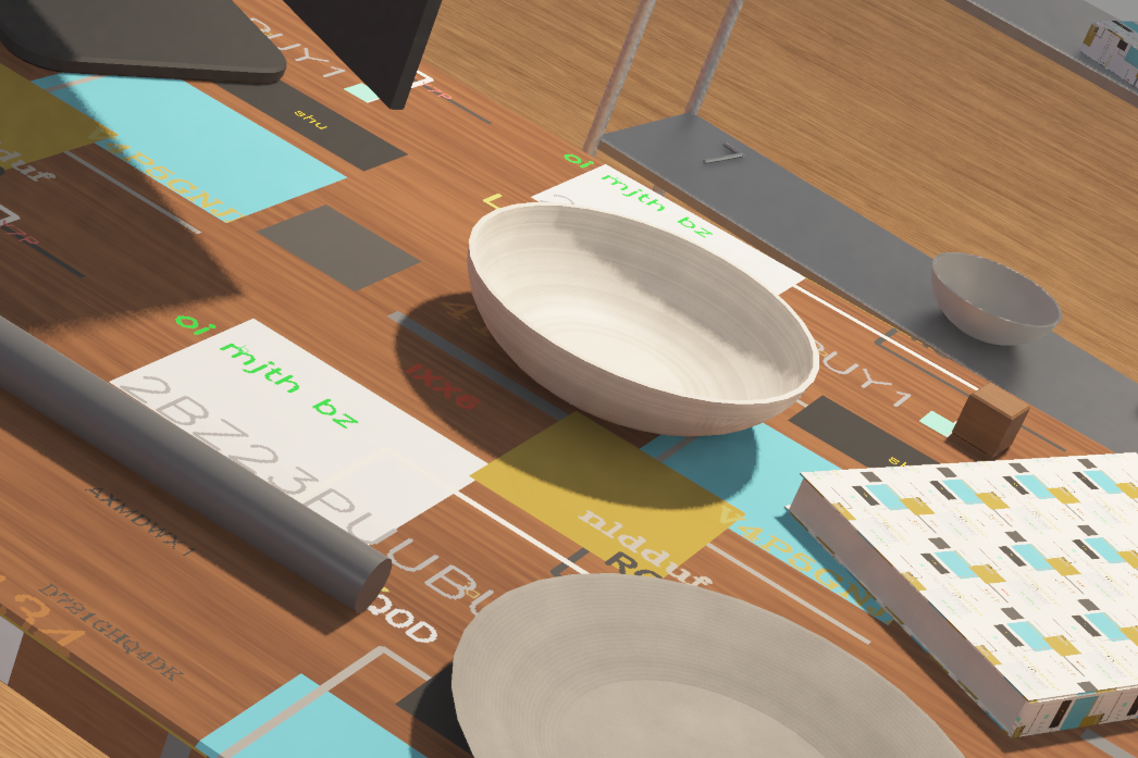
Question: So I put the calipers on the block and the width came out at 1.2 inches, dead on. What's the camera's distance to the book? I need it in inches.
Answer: 47.3

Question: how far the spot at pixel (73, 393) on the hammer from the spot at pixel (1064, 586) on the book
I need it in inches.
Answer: 18.7

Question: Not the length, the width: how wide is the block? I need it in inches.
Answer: 1.2

